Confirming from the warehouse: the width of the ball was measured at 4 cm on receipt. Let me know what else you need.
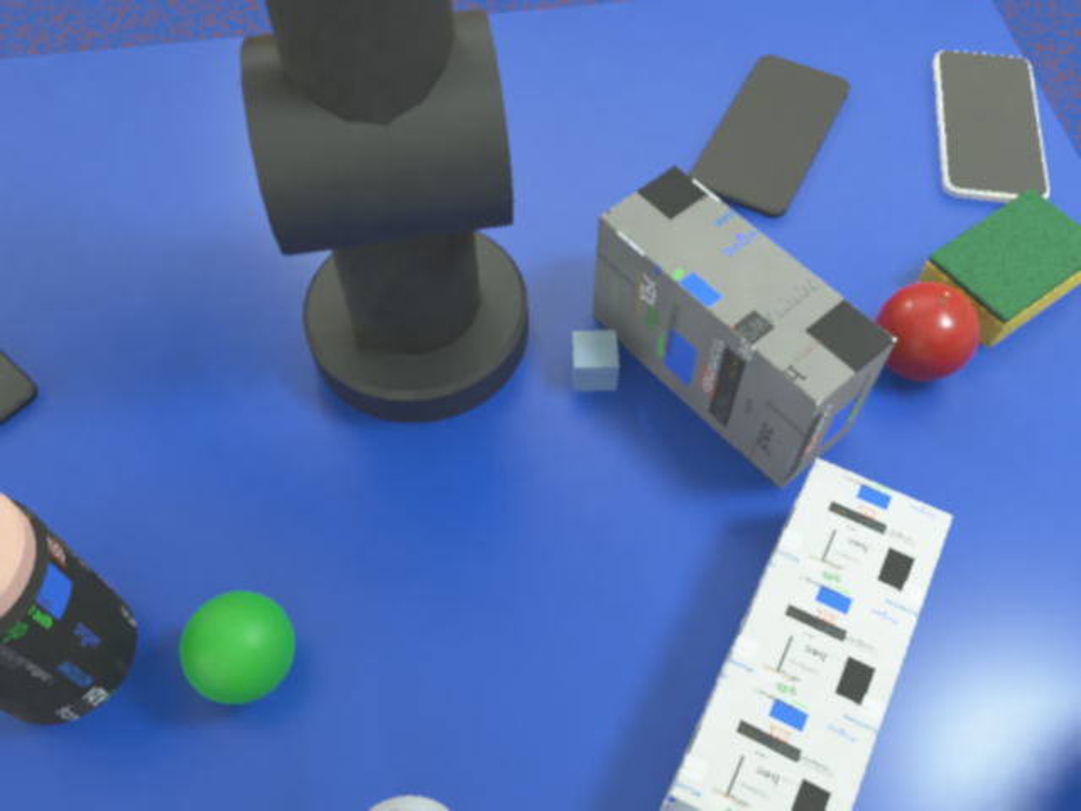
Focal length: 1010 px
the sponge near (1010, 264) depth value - 48 cm
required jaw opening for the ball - 4 cm
